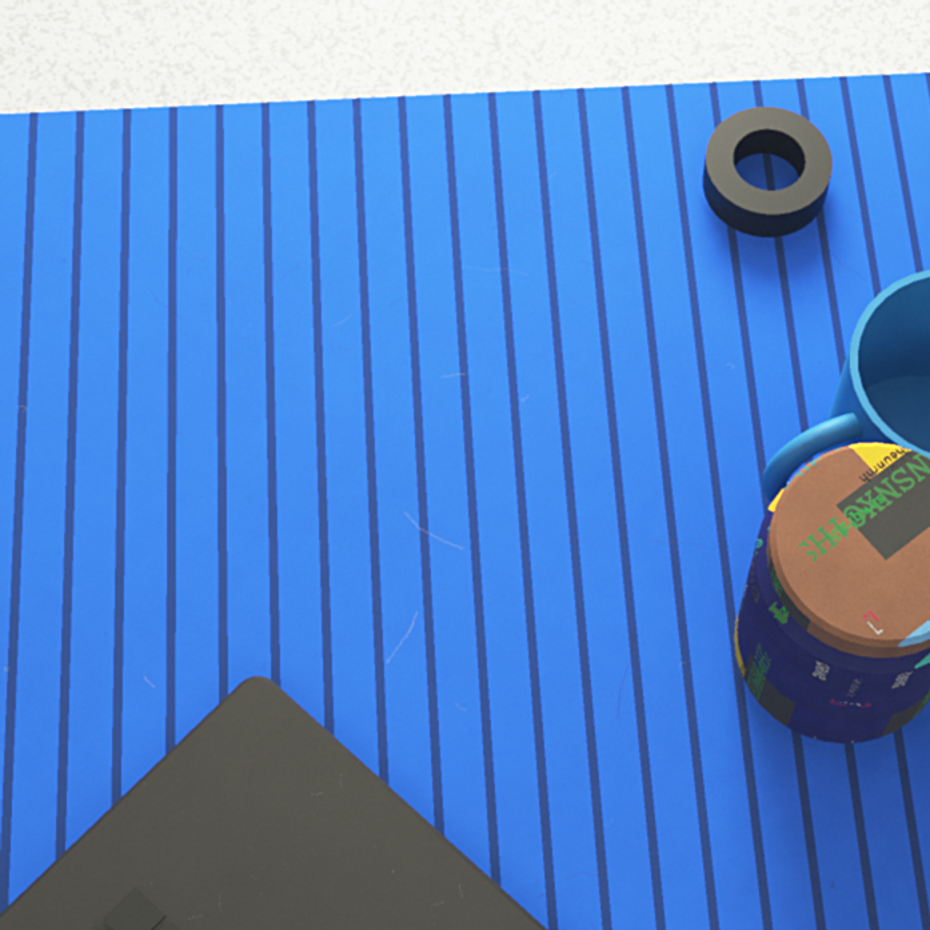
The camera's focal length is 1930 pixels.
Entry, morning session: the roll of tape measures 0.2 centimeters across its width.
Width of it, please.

About 5.5 centimeters, going by the photo. Is 0.2 centimeters a typo?

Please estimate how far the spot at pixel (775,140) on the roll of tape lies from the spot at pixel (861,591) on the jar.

27.2 centimeters

